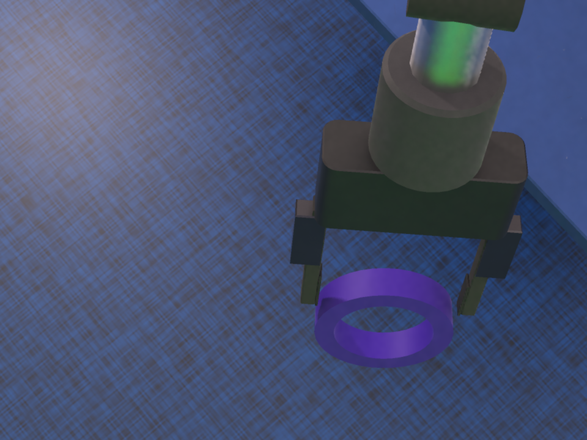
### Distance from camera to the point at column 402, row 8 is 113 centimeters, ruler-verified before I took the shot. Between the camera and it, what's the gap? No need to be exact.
113 centimeters

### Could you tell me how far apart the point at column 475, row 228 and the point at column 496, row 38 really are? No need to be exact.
44 centimeters

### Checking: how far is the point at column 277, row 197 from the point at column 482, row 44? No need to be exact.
113 centimeters

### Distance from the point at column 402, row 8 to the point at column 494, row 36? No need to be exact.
10 centimeters

